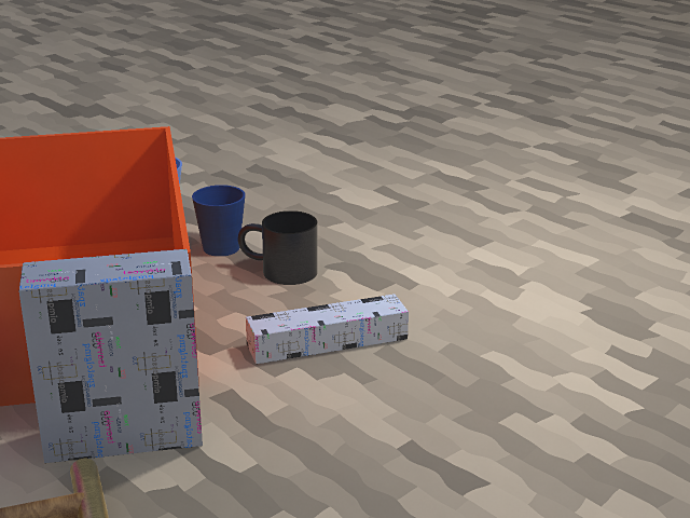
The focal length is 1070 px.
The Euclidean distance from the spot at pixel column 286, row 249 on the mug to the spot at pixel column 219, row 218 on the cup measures 0.4 feet.
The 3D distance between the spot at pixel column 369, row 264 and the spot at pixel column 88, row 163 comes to 1.4 feet.
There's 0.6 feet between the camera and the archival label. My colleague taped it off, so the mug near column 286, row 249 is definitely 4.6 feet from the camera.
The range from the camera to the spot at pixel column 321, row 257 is 4.9 feet.
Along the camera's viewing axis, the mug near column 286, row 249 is 4.6 feet out.
